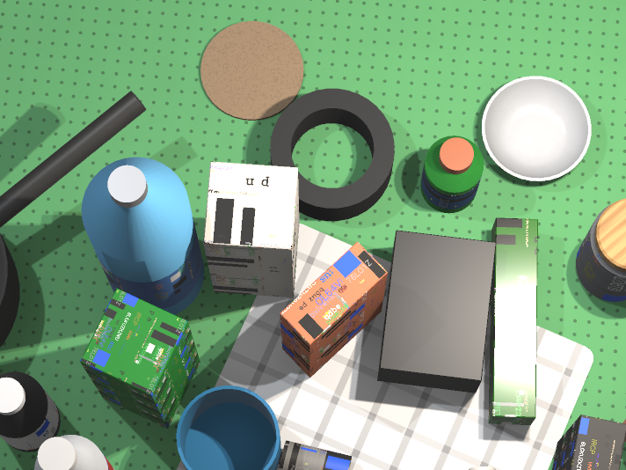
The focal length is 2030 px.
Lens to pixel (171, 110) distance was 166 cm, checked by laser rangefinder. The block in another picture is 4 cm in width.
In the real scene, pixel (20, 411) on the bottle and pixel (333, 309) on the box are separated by 24 cm, point to point.
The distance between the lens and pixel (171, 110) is 166 cm.
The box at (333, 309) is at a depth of 147 cm.
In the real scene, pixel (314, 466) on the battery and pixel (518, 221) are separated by 25 cm, point to point.
